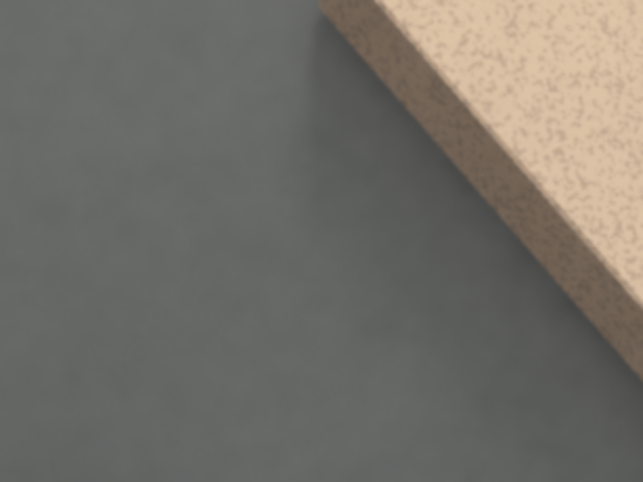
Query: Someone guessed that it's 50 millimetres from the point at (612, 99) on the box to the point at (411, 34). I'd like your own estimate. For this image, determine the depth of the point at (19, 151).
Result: 246 millimetres
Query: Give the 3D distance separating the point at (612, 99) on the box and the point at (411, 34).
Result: 44 millimetres
